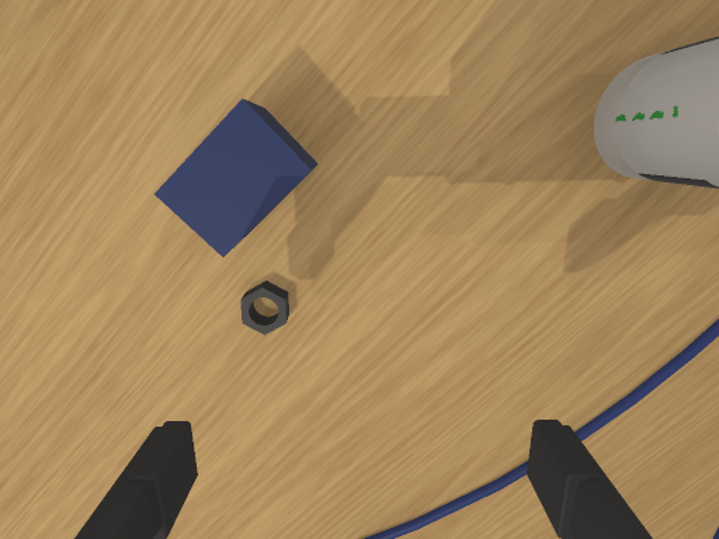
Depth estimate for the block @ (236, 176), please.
14cm

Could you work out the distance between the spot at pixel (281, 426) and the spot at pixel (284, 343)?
4.6cm

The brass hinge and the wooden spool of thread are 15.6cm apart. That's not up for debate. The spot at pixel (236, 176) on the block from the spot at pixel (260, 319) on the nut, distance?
7.4cm

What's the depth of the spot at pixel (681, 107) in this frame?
13.1cm

